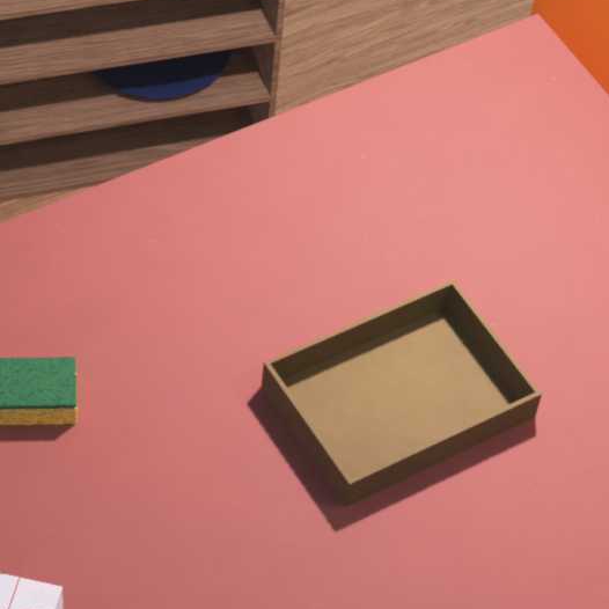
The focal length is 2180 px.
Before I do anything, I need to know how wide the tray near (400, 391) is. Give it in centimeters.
roughly 23 cm

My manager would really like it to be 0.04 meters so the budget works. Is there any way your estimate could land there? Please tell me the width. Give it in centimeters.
roughly 23 cm

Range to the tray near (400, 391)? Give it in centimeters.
roughly 221 cm

